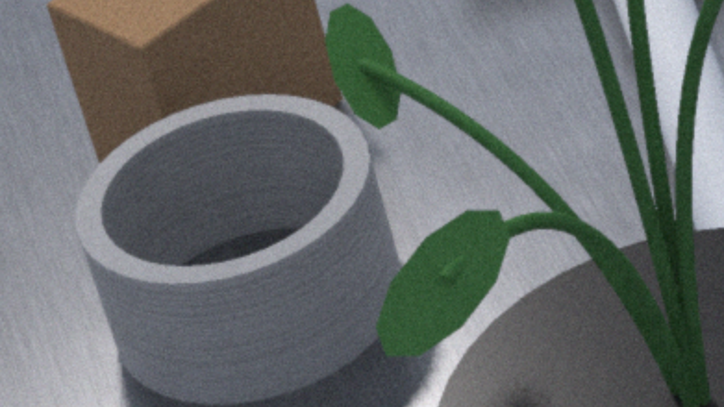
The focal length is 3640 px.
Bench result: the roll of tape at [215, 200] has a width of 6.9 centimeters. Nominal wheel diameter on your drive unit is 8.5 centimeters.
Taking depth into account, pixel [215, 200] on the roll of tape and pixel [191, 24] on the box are 4.4 centimeters apart.
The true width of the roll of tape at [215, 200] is 6.9 centimeters.
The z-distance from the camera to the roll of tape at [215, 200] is 89.7 centimeters.
